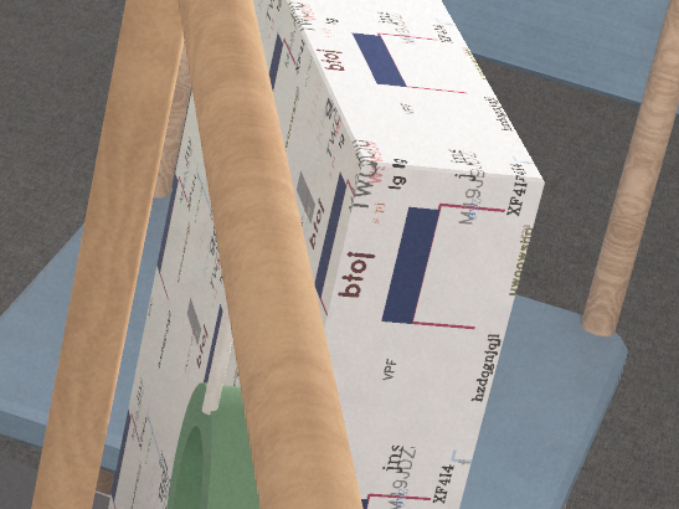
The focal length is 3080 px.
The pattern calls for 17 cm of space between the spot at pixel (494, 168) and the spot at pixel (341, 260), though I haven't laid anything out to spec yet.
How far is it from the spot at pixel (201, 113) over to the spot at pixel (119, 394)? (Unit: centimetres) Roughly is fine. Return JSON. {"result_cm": 169}
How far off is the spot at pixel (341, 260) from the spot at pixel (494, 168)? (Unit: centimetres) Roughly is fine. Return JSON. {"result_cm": 5}
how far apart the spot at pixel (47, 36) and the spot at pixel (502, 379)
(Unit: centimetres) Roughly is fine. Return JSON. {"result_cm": 170}
